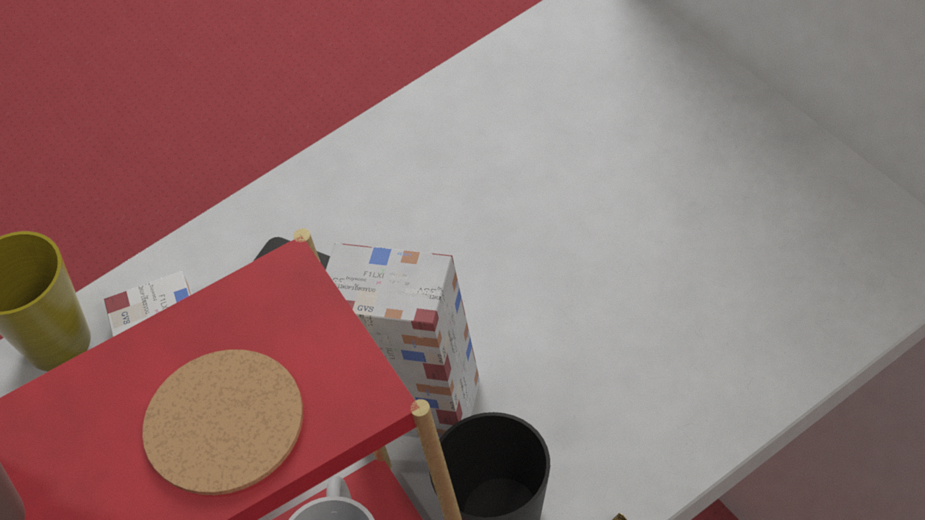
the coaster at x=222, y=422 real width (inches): 3.7
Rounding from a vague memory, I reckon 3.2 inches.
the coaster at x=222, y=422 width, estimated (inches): 3.7
